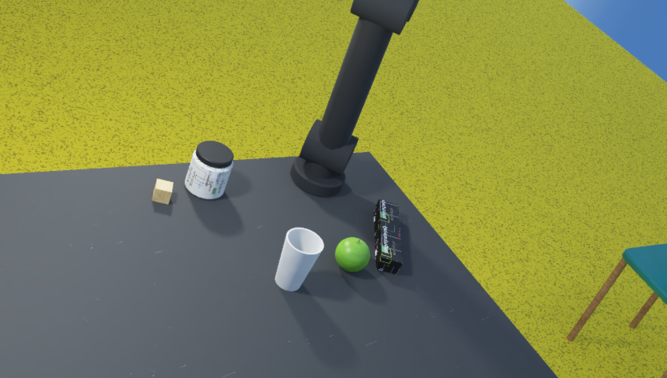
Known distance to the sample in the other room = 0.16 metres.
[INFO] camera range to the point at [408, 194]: 3.93 metres.
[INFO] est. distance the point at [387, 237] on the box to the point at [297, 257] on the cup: 0.31 metres.
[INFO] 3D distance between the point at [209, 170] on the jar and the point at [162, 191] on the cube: 0.1 metres.
